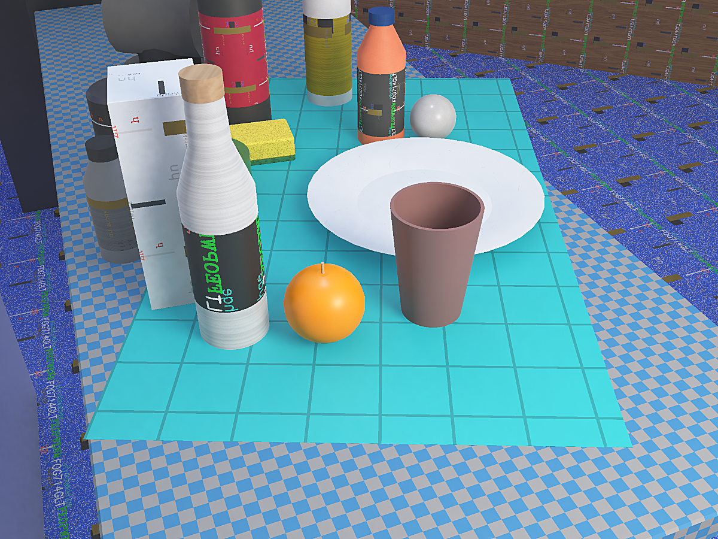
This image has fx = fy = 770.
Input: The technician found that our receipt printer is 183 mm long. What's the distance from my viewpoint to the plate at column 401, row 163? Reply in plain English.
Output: Close to 891 mm.
